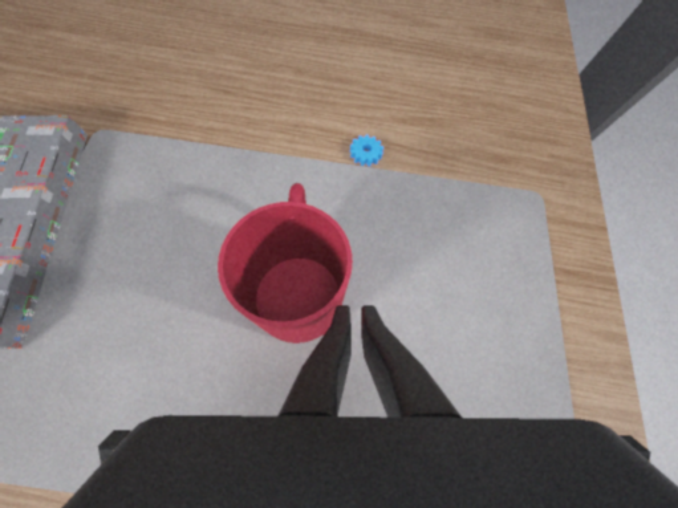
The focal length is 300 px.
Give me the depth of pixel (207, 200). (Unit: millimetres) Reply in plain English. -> Maybe 301 millimeters.
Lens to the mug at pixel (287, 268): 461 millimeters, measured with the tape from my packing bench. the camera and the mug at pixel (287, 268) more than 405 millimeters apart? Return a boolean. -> true
